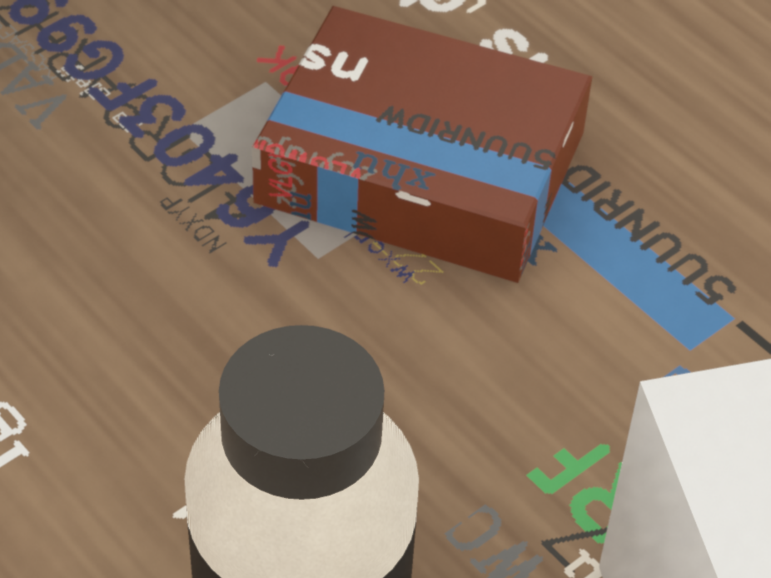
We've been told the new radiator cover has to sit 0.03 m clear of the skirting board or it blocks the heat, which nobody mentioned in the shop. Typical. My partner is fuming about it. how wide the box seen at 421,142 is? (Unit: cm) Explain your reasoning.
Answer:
Depth ≈ 50.5 cm
Edge pixels: (281, 96), (561, 181)
Apparent span = √((561 − 281)² + (181 − 96)²) = 293 px
Focal length ≈ 2000 px
True span = depth × apparent span / focal length = 50.5 × 293 / 2000 = 7.4 cm
